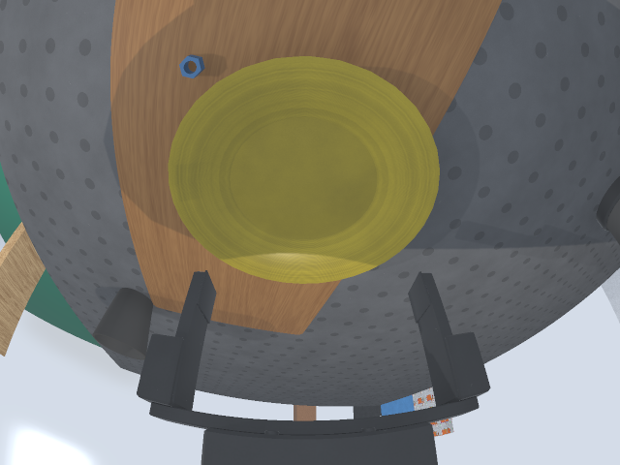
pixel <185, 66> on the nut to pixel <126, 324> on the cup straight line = 30 cm
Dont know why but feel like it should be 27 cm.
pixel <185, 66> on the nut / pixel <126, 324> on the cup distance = 30 cm
